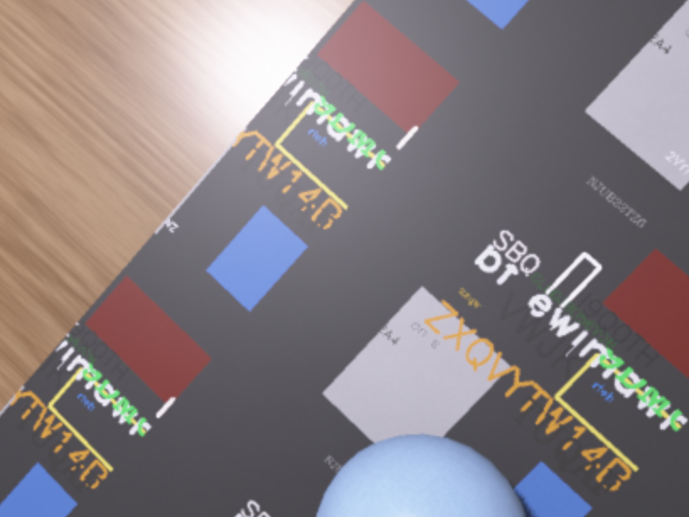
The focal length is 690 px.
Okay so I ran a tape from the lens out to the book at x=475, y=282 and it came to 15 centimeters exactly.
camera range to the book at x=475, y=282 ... 15 centimeters.
